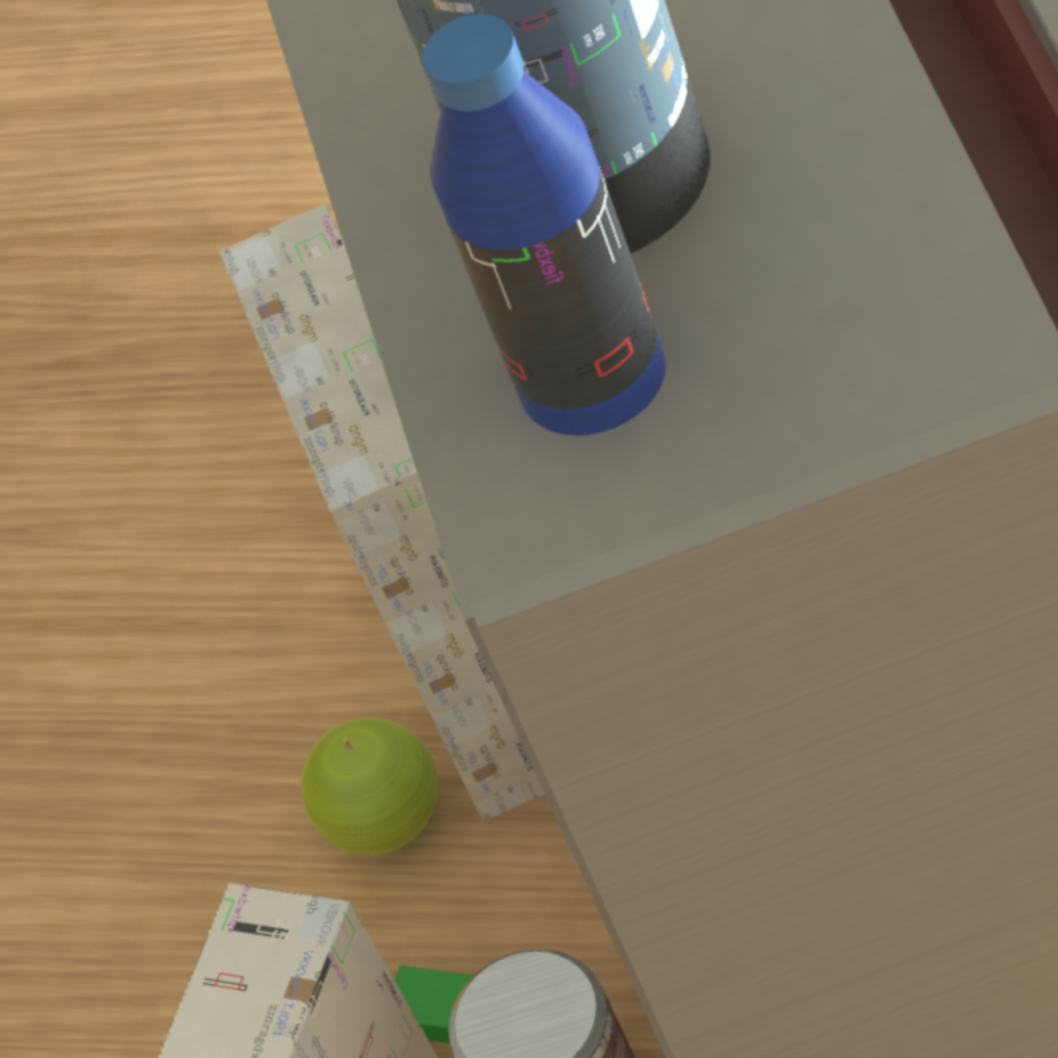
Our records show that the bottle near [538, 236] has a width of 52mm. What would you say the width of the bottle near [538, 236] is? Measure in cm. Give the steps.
True span ≈ 5.2 cm (as stated)
So the width is 5.2 cm.
